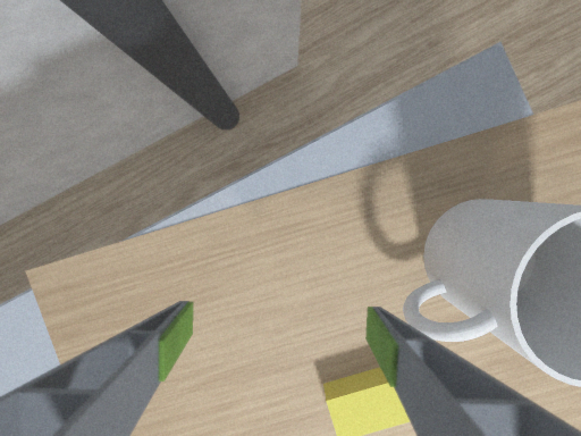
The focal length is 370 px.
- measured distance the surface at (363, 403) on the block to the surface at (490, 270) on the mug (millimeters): 143
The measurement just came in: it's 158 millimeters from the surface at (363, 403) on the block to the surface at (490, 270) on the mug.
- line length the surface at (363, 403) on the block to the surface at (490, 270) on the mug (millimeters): 158
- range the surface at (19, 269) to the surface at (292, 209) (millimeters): 1487
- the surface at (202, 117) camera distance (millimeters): 1325
